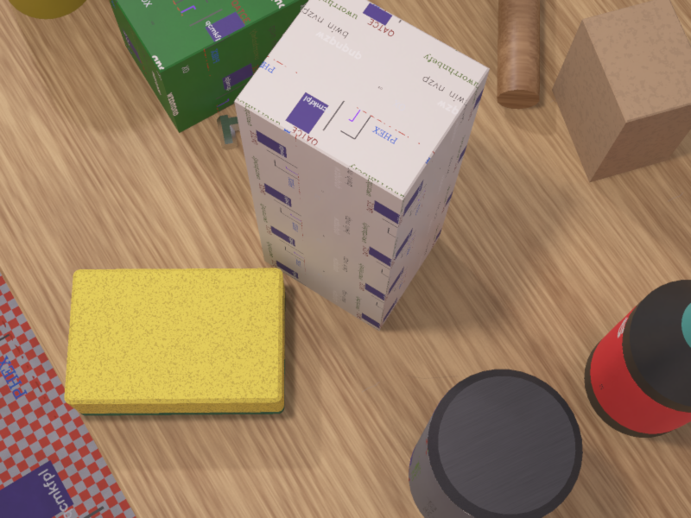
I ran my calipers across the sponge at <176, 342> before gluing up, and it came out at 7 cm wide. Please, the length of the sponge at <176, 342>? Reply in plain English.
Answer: The span of the sponge at <176, 342> along its longest direction is 10 cm.
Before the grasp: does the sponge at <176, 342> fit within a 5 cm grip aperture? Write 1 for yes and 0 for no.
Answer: 0
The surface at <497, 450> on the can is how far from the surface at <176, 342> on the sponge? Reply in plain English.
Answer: A straight line from the surface at <176, 342> on the sponge to the surface at <497, 450> on the can would be 17 cm long.
